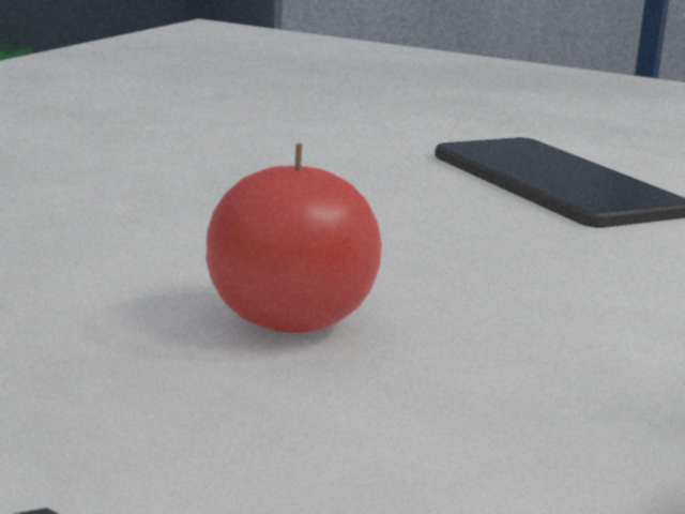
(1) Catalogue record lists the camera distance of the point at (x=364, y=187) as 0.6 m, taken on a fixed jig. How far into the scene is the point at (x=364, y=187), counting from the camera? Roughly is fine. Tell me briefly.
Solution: 0.6 m, going by the figure you gave.
